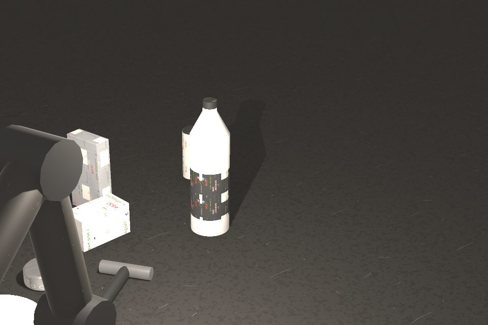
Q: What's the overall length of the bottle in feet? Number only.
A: 1
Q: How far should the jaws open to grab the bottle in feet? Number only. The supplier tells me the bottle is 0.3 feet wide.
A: 0.3
